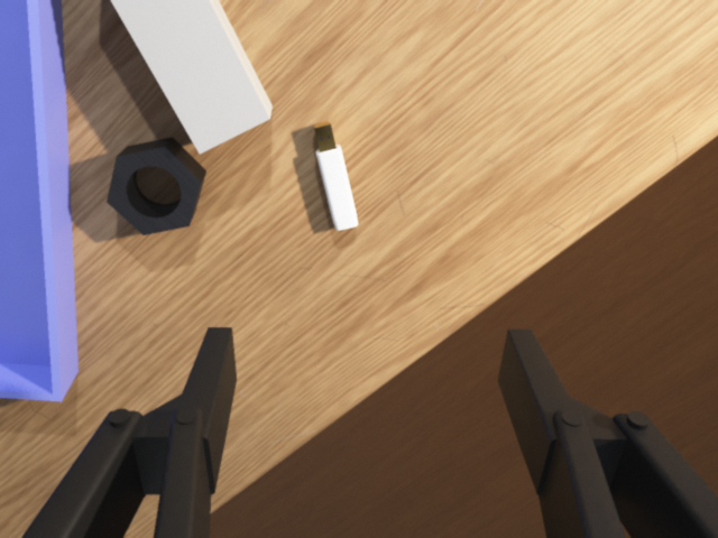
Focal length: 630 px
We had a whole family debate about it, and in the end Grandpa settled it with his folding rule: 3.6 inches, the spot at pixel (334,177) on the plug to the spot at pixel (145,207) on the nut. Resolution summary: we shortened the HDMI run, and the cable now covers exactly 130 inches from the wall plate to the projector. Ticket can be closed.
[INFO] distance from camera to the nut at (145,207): 11.6 inches
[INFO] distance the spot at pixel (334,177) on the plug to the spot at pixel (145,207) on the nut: 3.6 inches
